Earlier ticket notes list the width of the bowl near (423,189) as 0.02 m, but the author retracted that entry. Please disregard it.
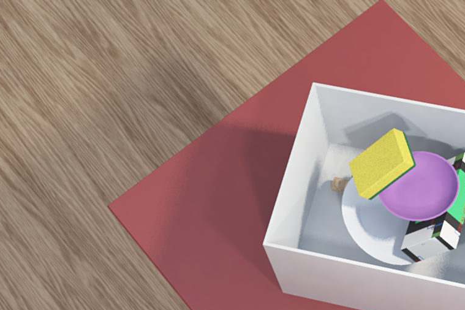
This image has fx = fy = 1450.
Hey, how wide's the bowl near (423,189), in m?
about 0.13 m

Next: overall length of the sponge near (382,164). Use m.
about 0.11 m

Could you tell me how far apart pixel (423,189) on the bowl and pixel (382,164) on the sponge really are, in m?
about 0.1 m

